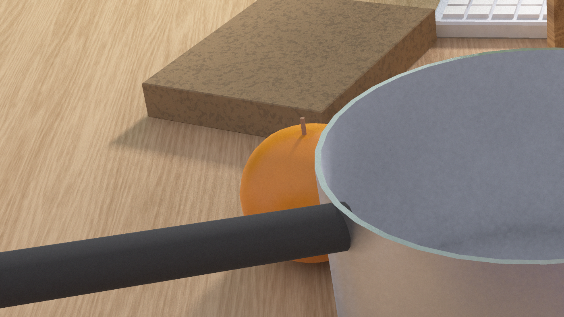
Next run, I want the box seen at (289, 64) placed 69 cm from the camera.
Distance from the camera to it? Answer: About 87.8 cm.
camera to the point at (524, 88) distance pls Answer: About 65.7 cm.
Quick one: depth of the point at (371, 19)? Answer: About 93.1 cm.
